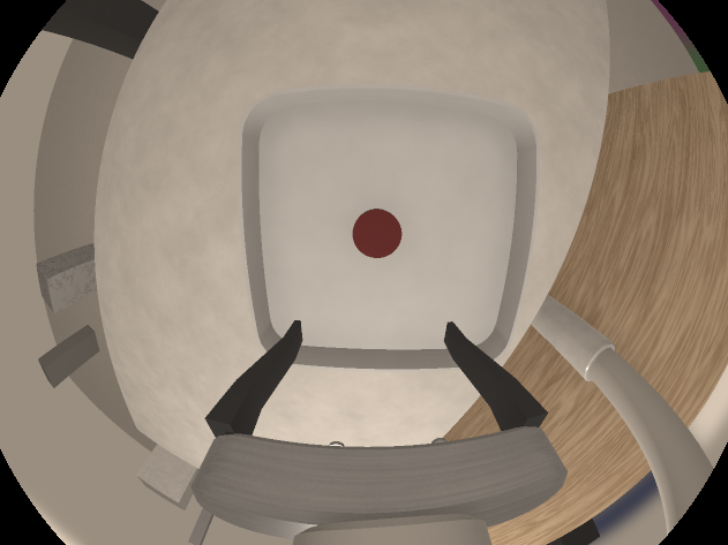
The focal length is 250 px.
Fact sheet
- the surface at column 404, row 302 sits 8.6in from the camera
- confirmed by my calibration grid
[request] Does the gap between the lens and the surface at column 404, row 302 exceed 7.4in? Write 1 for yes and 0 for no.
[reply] 1
